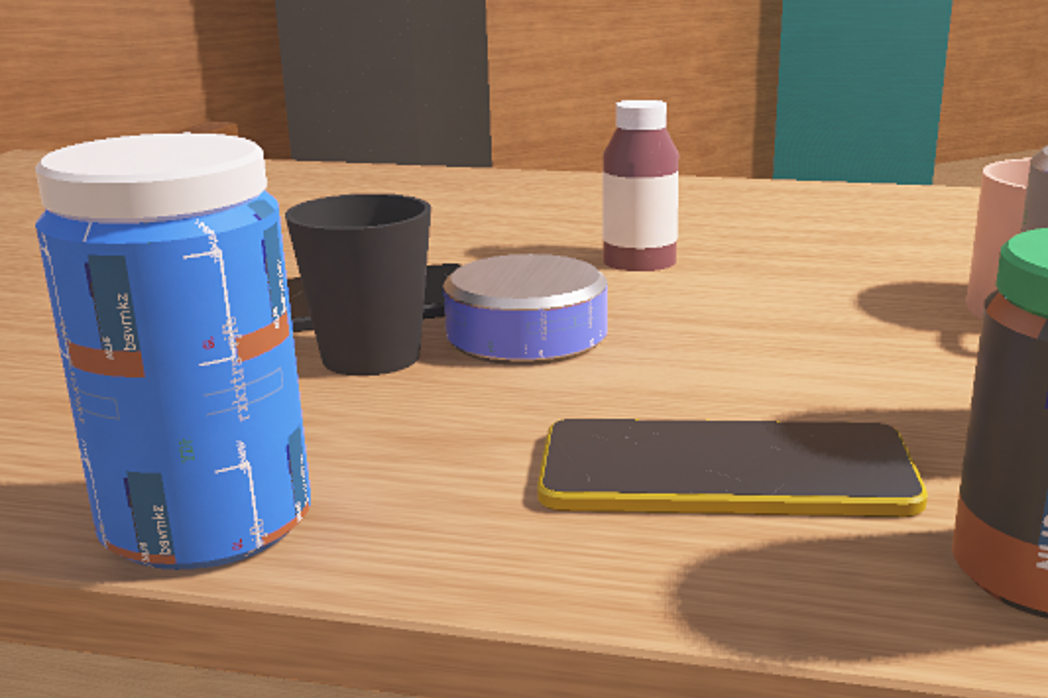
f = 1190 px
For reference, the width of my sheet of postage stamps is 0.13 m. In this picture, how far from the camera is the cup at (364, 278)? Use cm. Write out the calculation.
Actual span: about 5.7 cm
Endpoints: (303, 284), (423, 284)
Span in the image = 423 - 303 = 120 px
Distance = focal length * actual span / span in the image = 1190 * 5.7 / 120 = 56.5 cm
